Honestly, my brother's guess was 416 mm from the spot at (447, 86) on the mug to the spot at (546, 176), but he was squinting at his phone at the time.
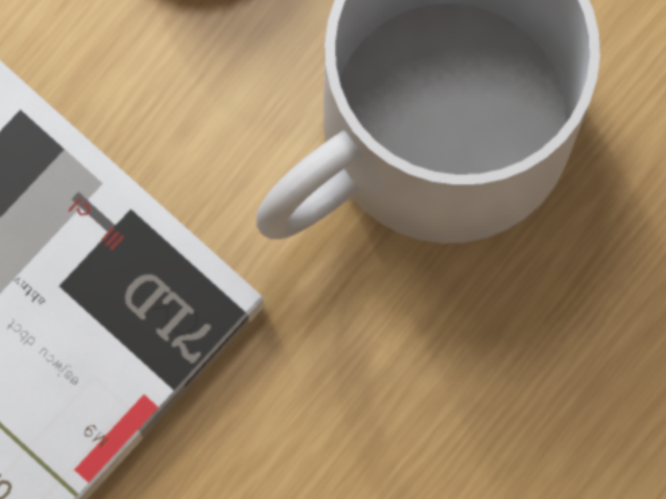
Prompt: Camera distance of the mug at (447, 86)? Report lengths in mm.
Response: 1191 mm.

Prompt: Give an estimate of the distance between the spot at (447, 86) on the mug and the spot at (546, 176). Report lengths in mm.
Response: 74 mm.

